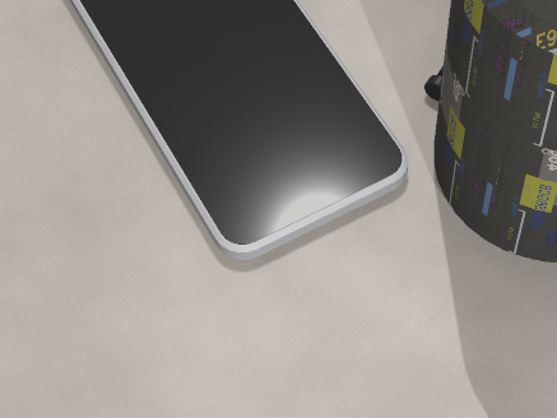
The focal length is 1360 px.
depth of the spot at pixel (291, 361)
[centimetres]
Around 42 cm

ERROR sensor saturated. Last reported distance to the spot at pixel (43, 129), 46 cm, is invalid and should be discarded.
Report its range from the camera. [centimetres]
Around 47 cm

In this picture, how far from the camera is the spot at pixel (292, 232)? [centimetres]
Around 44 cm

